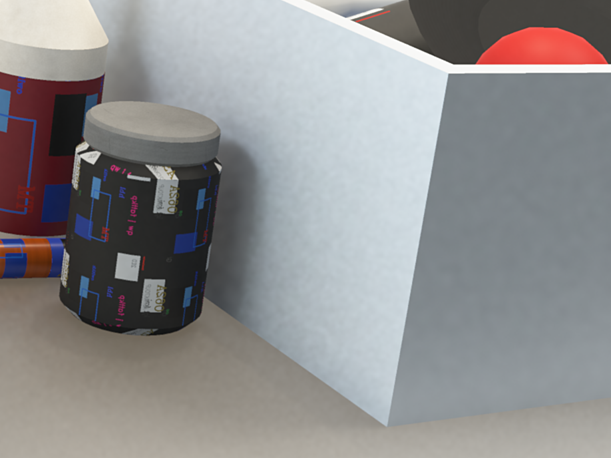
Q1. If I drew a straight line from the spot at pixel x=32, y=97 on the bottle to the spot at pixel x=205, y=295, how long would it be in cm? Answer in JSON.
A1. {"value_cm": 13.9}

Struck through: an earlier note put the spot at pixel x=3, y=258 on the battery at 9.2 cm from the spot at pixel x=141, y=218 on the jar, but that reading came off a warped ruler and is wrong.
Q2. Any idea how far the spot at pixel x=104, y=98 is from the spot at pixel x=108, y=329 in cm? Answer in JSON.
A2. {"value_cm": 19.8}

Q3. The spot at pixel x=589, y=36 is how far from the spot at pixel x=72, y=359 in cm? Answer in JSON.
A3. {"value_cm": 41.6}

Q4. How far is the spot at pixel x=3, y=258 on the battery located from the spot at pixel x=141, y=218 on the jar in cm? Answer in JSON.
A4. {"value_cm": 10.1}

